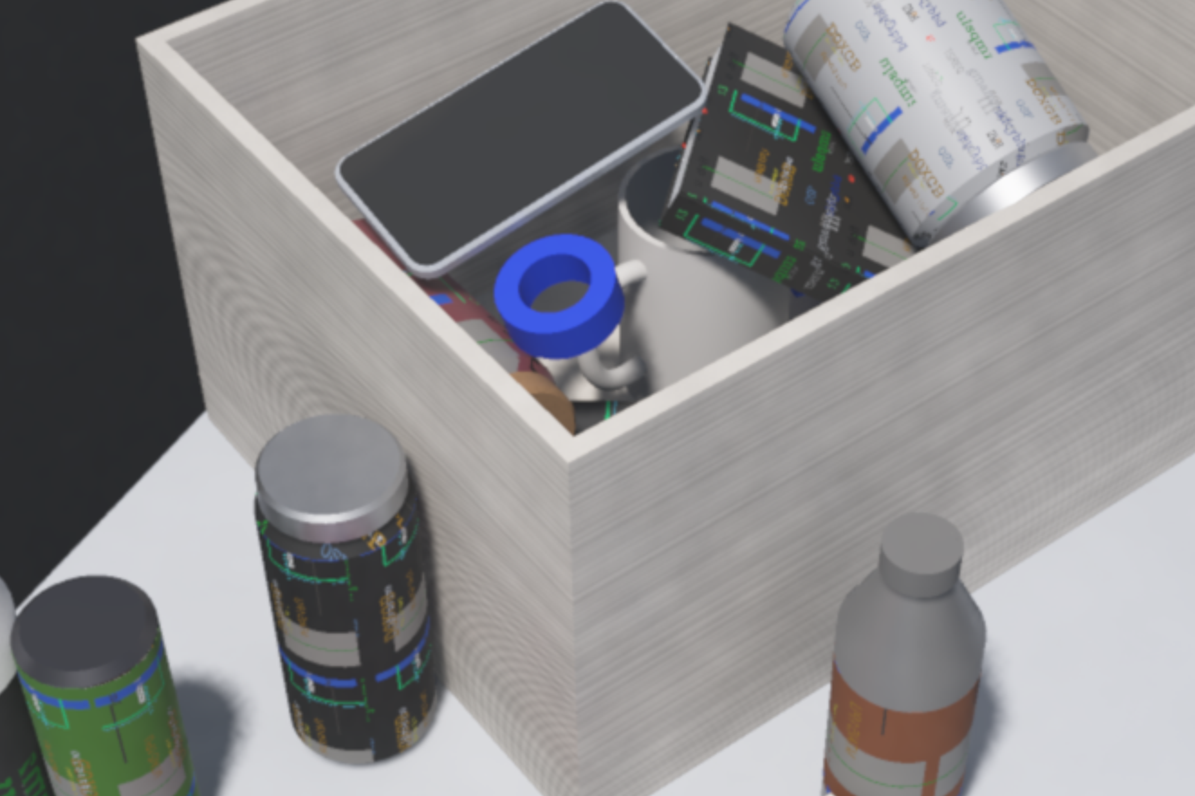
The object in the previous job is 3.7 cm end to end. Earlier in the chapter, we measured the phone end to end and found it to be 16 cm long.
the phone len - 16 cm
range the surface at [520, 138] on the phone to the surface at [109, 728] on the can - 33 cm
